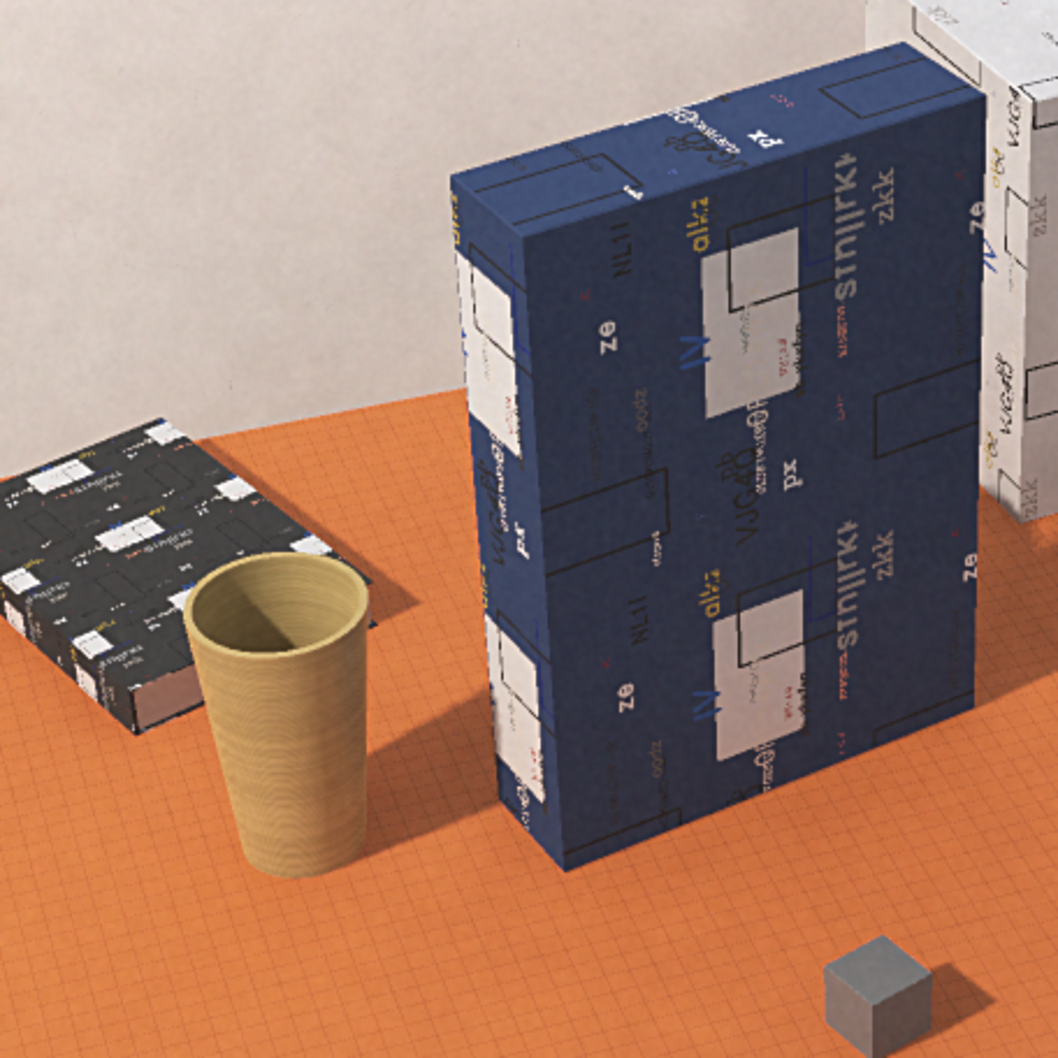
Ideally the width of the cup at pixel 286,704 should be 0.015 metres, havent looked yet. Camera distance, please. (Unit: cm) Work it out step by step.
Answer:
Real size ≈ 5.8 cm
Edges: (209, 715), (365, 715)
Size in pixels = 365 - 209 = 156 px
Focal length ≈ 3330 px
Distance from the camera = focal length · real size / size in pixels = 3330 · 5.8 / 156 = 123.8 cm
